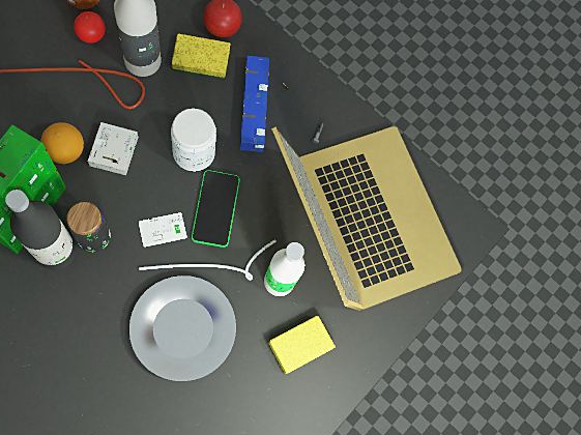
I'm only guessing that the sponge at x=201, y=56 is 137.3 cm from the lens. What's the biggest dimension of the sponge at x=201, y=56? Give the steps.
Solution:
Distance ~ 142.7 cm
Opposite edges: (174, 51), (226, 61)
Size in pixels = sqrt((226 - 174)**2 + (61 - 51)**2) = 53 px
Focal length ~ 690 px
Actual size = distance * size in pixels / focal length = 142.7 * 53 / 690 = 11.0 cm
